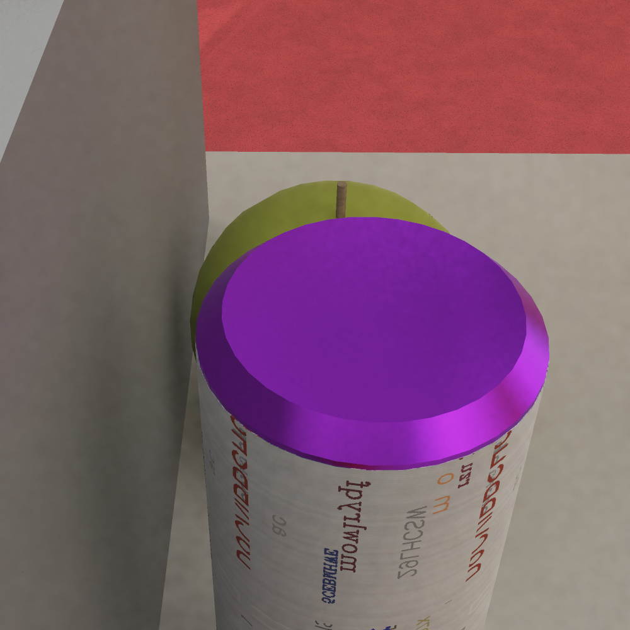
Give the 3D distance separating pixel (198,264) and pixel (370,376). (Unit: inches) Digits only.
8.5
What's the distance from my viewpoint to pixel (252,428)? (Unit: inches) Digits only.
5.6
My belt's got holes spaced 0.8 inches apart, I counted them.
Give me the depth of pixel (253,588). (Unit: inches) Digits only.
6.6
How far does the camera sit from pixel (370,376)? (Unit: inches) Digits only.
5.7
